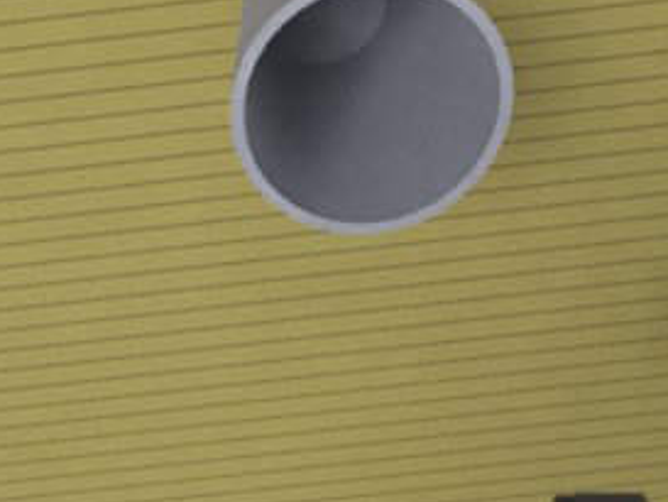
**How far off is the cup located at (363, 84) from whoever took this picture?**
343mm

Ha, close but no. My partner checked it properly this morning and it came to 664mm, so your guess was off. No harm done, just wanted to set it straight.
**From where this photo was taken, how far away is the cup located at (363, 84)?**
664mm

